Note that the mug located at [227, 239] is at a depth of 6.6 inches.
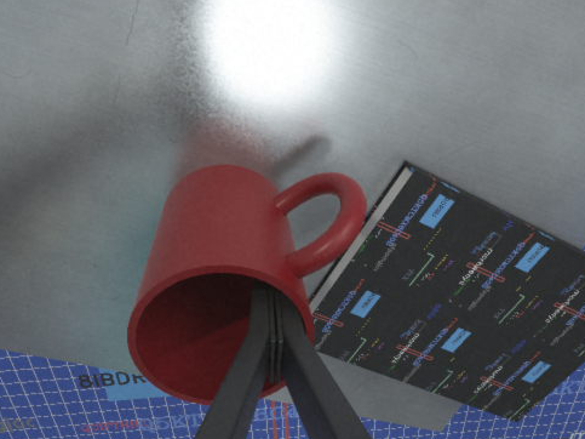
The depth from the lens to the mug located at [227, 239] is 6.6 inches.
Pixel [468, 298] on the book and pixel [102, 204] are 8.9 inches apart.
